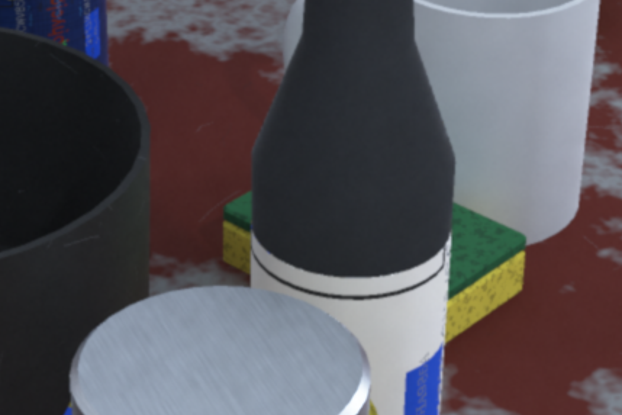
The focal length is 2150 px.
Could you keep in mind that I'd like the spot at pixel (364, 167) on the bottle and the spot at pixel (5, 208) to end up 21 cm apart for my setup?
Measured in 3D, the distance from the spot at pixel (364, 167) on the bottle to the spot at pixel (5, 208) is 26 cm.
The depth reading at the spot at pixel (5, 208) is 83 cm.
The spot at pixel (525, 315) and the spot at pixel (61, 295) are 20 cm apart.
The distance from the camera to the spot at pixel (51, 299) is 68 cm.
